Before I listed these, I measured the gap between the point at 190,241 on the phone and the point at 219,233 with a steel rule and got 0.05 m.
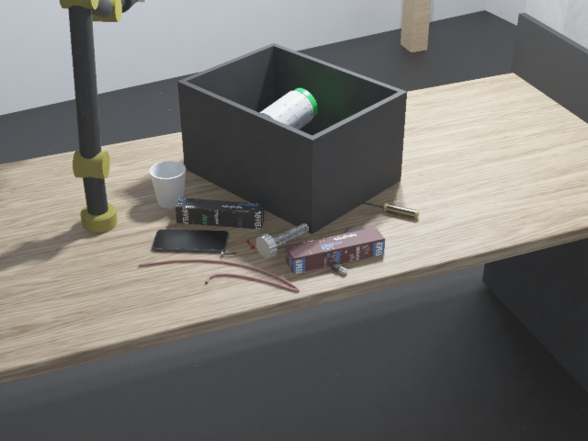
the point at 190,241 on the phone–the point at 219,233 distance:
0.05 m
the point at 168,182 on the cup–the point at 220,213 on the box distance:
0.11 m
